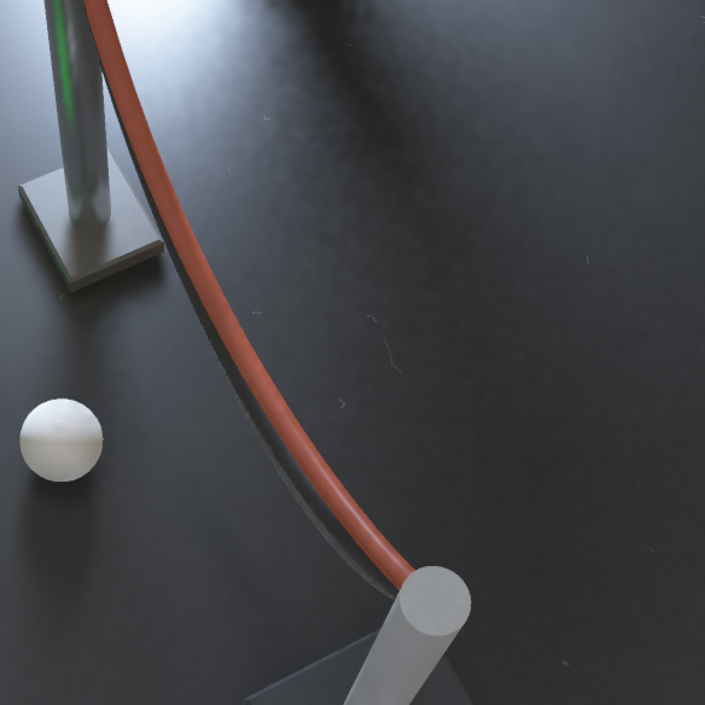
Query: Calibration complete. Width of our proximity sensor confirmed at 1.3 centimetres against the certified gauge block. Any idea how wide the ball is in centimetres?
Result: 4.1 centimetres
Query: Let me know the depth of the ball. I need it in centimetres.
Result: 75.8 centimetres
